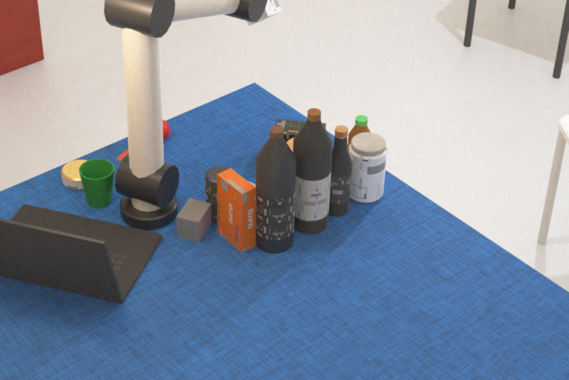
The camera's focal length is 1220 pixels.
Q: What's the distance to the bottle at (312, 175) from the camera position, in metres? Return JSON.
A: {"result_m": 2.72}
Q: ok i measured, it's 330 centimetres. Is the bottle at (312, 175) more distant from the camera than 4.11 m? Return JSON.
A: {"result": false}
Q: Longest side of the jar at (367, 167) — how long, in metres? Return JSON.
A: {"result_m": 0.2}
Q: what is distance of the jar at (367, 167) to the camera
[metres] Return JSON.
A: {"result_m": 3.46}
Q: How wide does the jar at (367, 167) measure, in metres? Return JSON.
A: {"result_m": 0.09}
